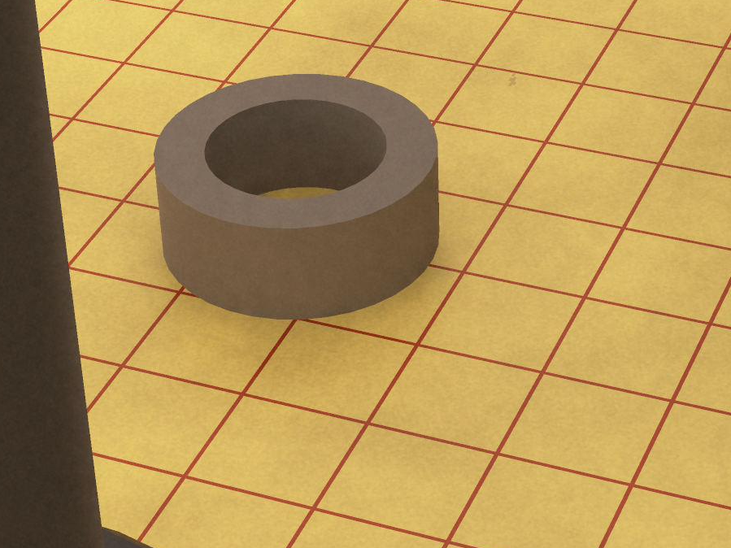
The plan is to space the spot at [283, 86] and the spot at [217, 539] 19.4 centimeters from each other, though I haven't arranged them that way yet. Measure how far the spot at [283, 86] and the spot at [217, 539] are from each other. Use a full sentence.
Going straight from the spot at [283, 86] to the spot at [217, 539] covers 10.3 centimeters.

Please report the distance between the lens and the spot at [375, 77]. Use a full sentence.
The depth of the spot at [375, 77] is 48.7 centimeters.

